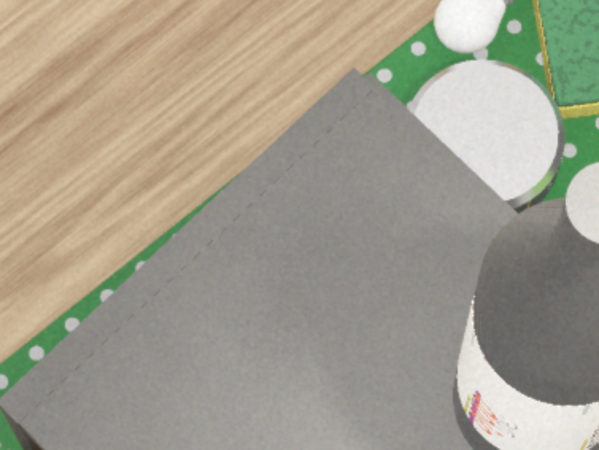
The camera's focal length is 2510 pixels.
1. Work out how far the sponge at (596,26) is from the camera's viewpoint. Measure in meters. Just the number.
1.35
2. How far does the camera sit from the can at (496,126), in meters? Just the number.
1.325
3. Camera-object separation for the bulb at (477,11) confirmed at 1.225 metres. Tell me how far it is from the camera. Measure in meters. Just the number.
1.225
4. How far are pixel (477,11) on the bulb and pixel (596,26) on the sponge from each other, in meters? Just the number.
0.059
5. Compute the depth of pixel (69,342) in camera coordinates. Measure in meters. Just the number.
1.059
